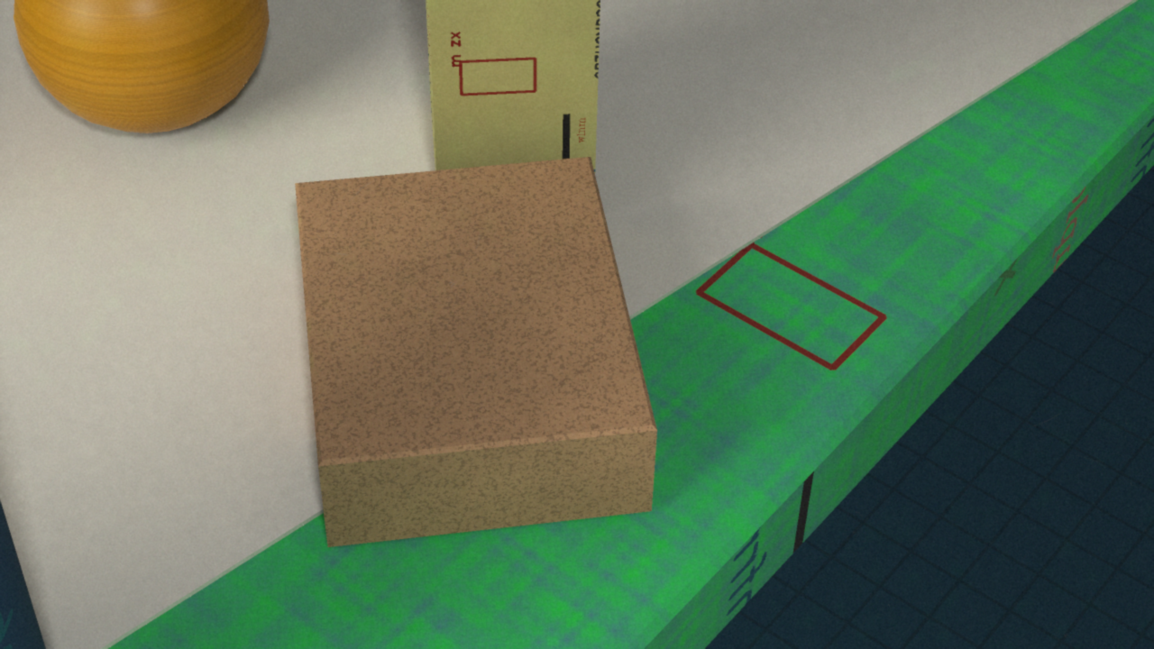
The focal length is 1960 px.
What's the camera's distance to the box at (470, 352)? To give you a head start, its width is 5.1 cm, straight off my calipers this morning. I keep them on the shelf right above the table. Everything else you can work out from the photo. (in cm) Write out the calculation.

Real span = 5.1 cm, as given
Edges: (310, 365), (632, 329)
Span in the image = sqrt((632 - 310)^2 + (365 - 329)^2) = 324 px
Distance = focal length * real span / span in the image = 1960 * 5.1 / 324 = 30.9 cm
